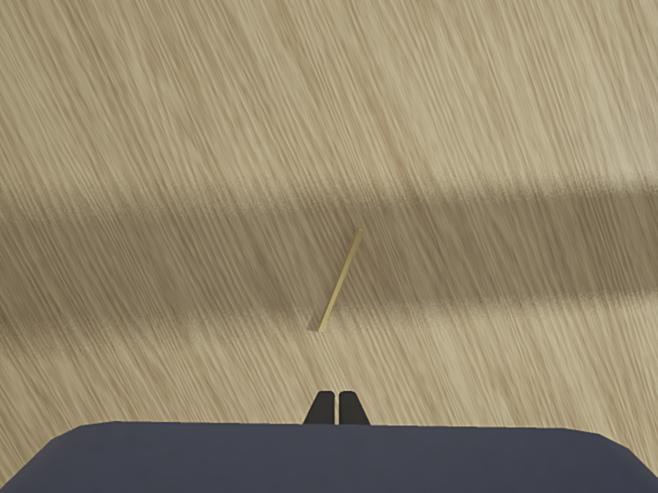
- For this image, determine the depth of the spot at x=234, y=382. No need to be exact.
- 32 cm
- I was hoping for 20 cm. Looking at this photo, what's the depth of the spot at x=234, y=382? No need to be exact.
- 32 cm
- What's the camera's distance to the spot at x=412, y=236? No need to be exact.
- 30 cm
